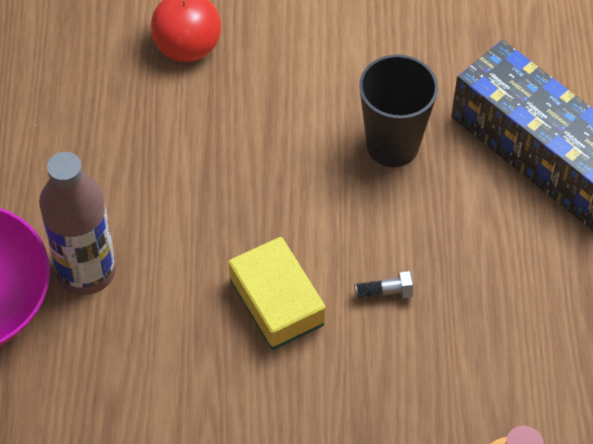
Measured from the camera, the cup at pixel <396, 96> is 1.65m away.
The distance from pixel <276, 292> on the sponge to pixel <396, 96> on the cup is 0.26m.
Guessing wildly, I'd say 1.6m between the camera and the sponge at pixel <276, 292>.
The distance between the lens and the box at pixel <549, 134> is 1.59m.
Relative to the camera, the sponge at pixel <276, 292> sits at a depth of 1.53m.
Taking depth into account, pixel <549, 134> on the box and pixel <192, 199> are 0.36m apart.
